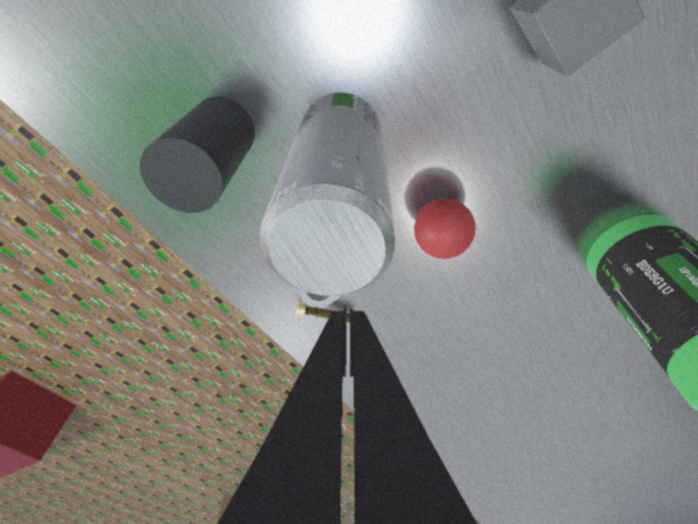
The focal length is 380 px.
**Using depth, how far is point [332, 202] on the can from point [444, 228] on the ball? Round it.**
5 inches

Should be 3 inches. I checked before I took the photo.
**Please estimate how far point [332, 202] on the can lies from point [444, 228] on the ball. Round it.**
3 inches

